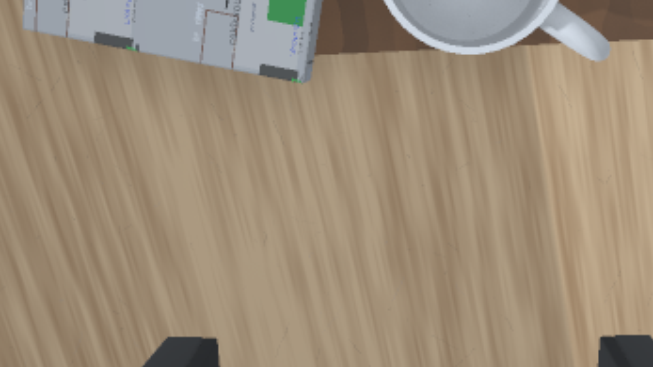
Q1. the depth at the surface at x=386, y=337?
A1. 0.445 m

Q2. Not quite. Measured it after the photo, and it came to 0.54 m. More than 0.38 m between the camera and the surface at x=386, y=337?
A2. yes

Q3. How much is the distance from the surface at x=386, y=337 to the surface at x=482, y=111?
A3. 0.171 m

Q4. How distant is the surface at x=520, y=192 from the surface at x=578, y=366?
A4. 0.133 m

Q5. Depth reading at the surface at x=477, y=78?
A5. 0.494 m

